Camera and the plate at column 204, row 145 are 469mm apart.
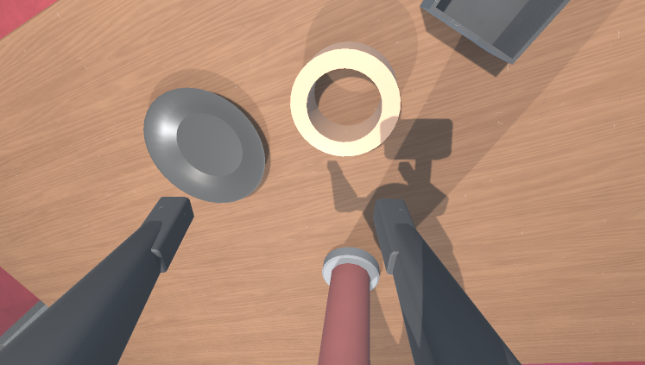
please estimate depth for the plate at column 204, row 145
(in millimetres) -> 469
